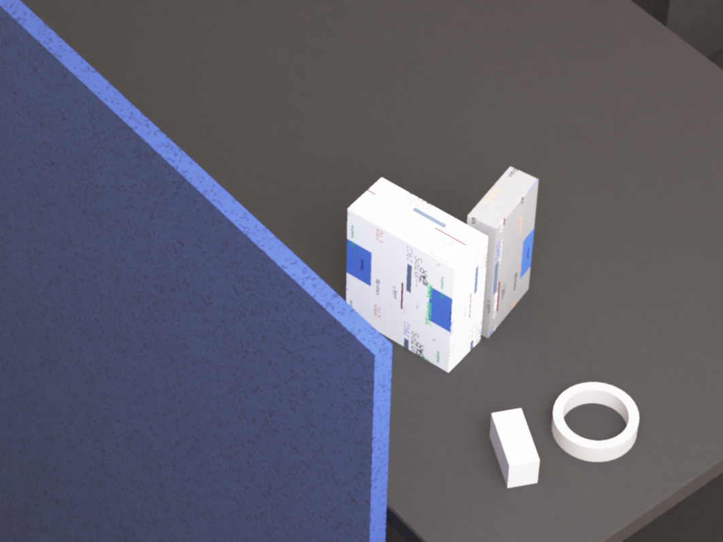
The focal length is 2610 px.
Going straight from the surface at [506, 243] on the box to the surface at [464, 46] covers 51 centimetres.
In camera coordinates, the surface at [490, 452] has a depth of 297 centimetres.
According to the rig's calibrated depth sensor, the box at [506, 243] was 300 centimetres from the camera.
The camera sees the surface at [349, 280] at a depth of 307 centimetres.
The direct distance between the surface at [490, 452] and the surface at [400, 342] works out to 19 centimetres.
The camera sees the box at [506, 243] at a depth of 300 centimetres.
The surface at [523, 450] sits 292 centimetres from the camera.
